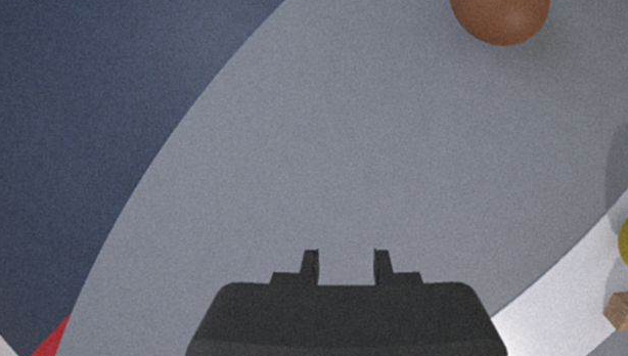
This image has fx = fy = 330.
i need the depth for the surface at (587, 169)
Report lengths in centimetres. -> Roughly 23.5 centimeters
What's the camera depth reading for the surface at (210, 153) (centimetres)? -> Roughly 27.6 centimeters
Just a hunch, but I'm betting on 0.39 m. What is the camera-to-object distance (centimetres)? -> Roughly 27.6 centimeters
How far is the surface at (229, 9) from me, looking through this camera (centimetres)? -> Roughly 111.7 centimeters
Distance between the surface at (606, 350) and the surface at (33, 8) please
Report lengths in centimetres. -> Roughly 247.8 centimeters
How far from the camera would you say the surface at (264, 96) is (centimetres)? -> Roughly 25.6 centimeters
